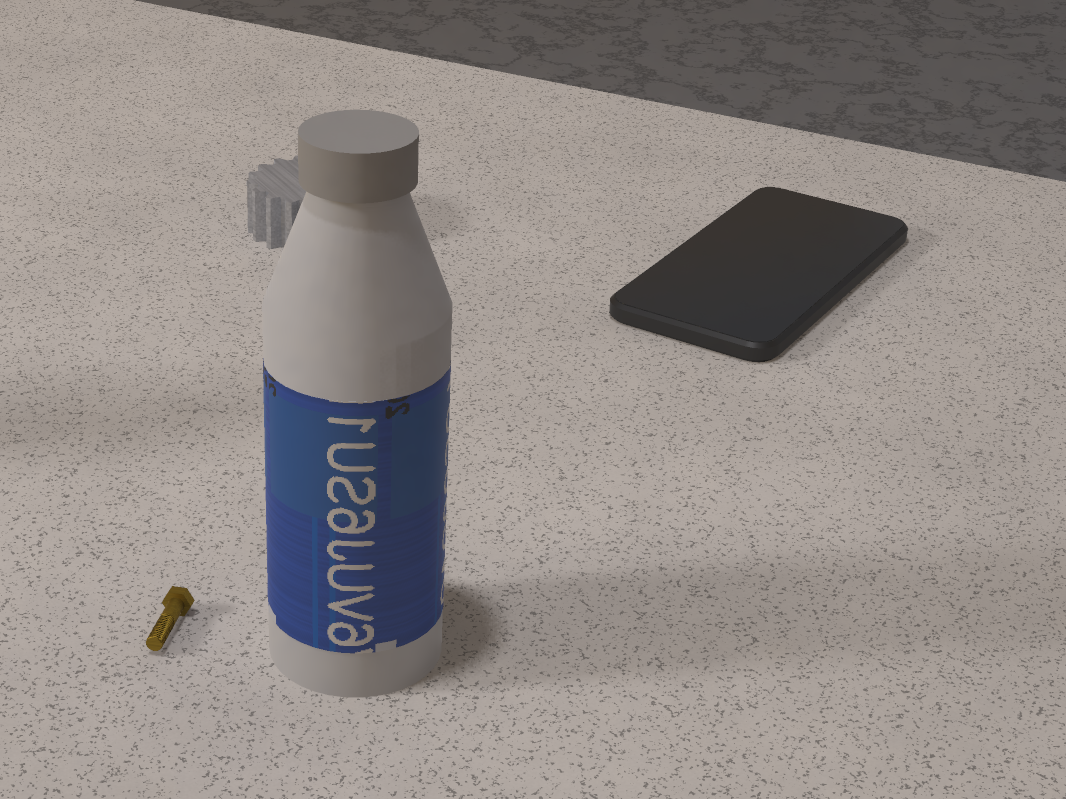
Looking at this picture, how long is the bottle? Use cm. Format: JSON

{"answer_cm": 16.1}

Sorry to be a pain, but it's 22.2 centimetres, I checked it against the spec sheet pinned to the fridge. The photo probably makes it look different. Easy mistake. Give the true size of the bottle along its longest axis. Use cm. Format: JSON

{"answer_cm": 22.2}

